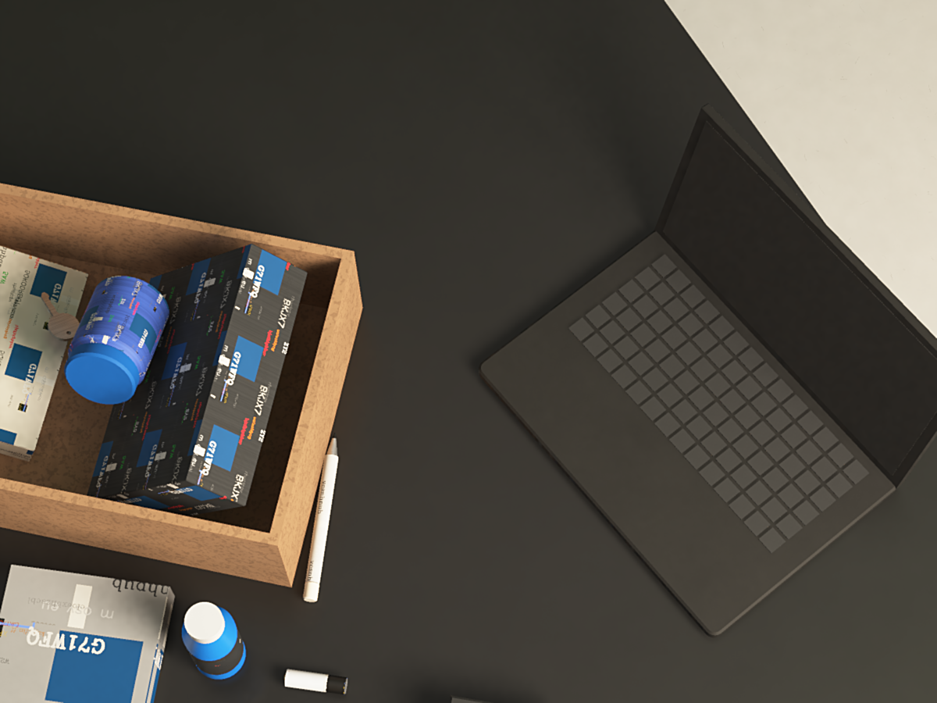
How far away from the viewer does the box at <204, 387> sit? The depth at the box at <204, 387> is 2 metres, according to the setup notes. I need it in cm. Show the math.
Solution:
Depth = 200.0 cm (as stated)
There's nothing to calculate: the depth is 200.0 cm.
